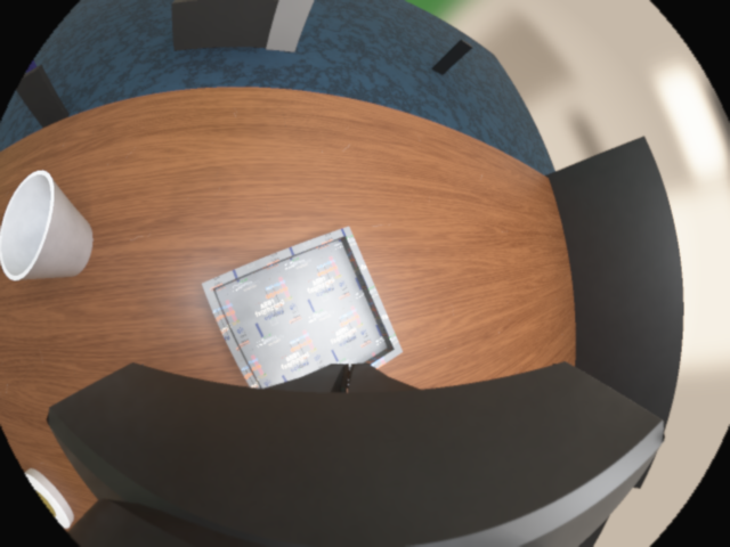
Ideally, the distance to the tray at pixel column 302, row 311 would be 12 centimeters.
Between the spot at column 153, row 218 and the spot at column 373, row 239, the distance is 22 centimeters.
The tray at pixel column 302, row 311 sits 20.8 centimeters from the camera.
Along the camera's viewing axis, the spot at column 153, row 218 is 15.9 centimeters out.
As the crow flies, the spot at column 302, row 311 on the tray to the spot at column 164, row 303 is 12.5 centimeters.
